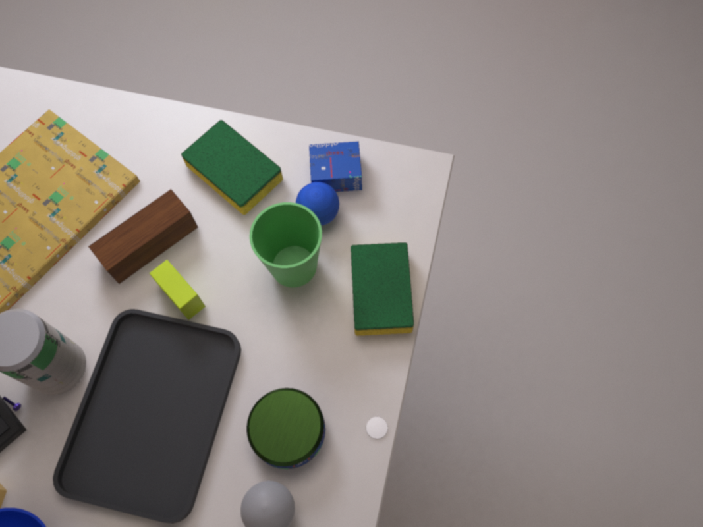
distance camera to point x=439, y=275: 1.533 metres
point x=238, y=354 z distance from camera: 0.82 metres
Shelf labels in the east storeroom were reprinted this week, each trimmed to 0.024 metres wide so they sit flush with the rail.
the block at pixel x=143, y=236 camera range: 0.845 metres
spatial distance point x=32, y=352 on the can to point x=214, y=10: 1.339 metres
